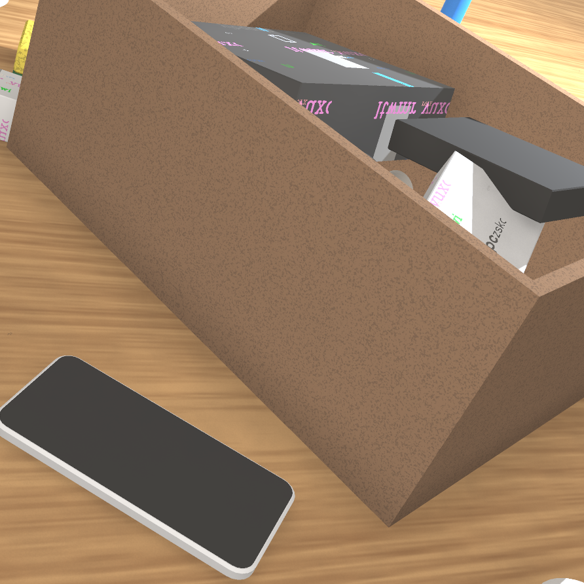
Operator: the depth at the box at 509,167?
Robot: 612 millimeters
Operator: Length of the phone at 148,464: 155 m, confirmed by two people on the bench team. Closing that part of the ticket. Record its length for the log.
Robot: It looks closer to 155 millimeters, so I'd double-check that 155 m.
